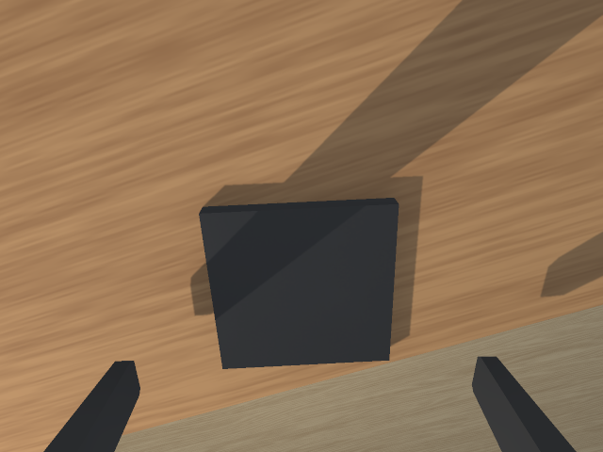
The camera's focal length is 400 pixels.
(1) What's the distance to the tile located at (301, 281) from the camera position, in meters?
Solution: I'd estimate 0.119 metres.
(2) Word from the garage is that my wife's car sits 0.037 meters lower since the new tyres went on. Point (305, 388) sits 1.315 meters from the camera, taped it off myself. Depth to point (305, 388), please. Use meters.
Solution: I'll go with the given 1.315 metres.
